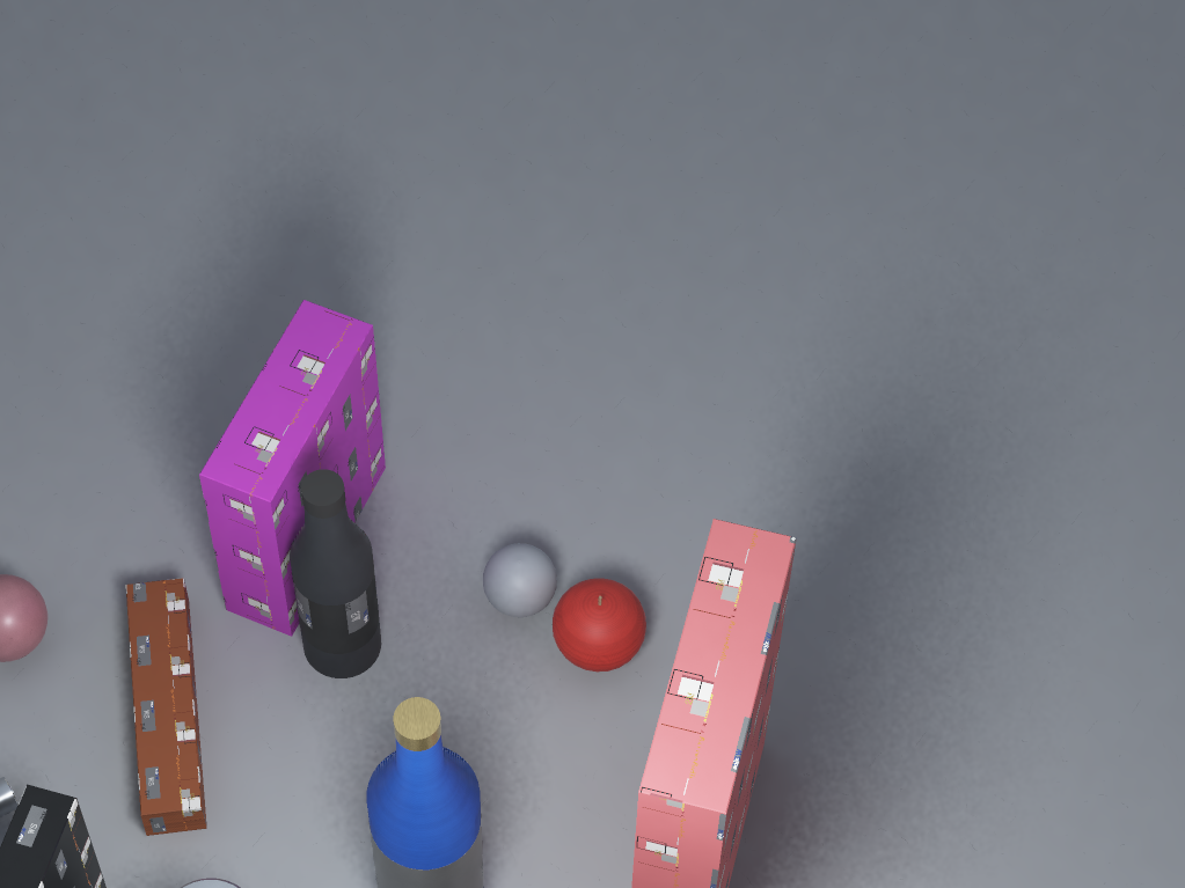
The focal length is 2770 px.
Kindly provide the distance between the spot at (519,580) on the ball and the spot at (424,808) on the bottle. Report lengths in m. around 0.32 metres
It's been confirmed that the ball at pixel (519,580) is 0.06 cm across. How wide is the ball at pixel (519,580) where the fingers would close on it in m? It looks closer to 0.06 metres, so I'd double-check that 0.06 cm.
